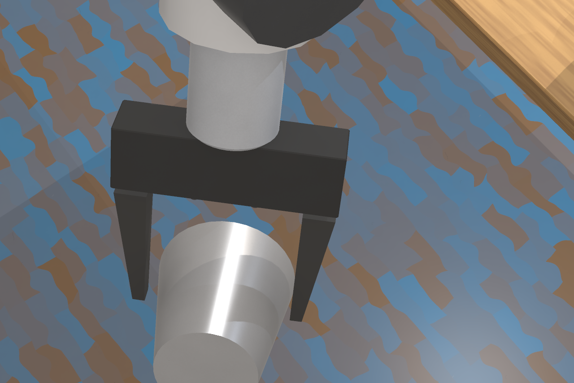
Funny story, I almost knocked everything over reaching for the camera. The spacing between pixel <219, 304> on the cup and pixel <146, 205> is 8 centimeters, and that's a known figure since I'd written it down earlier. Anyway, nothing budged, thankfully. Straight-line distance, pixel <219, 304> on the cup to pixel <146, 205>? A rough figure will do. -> 8 centimeters
